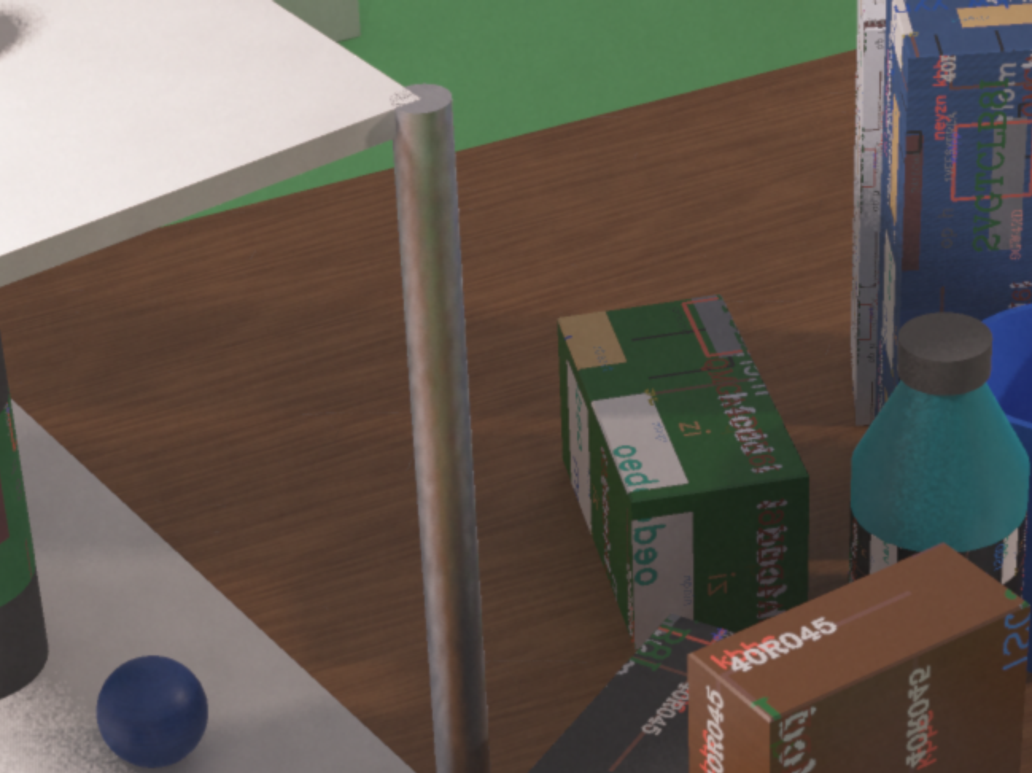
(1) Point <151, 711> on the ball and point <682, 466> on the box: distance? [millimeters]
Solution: 215 mm
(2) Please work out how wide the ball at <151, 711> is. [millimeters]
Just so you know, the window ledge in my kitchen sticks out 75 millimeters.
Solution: 39 mm
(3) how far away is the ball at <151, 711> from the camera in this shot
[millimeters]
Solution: 1155 mm
